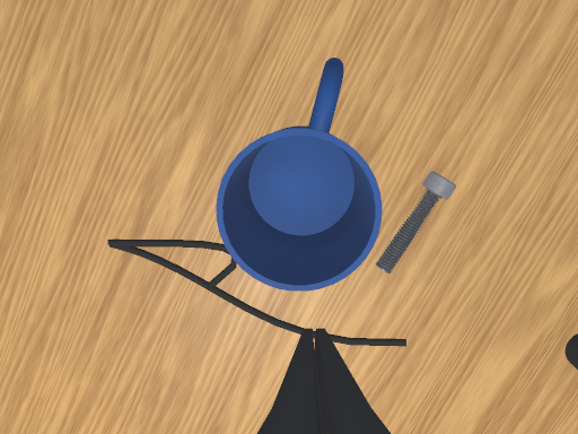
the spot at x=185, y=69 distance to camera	11.6 inches
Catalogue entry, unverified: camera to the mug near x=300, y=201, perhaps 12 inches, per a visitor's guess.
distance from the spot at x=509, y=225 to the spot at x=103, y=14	11.6 inches
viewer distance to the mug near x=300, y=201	12.1 inches
